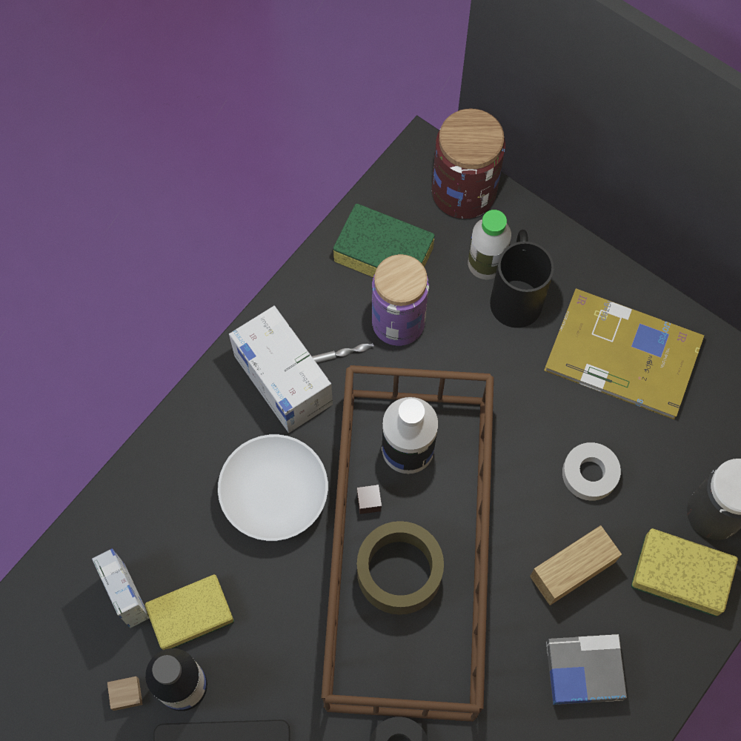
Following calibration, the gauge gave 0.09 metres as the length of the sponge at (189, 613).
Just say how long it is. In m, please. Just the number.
0.09
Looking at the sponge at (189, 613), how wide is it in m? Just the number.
0.06
